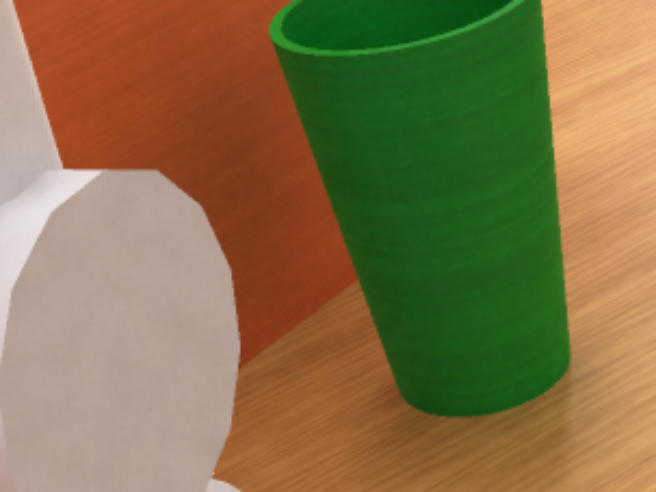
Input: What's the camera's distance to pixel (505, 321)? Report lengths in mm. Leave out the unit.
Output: 458
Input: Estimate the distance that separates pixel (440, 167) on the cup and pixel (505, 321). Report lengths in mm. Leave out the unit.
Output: 49
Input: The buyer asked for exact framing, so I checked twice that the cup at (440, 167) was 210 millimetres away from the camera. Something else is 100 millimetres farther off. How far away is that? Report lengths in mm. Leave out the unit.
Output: 310
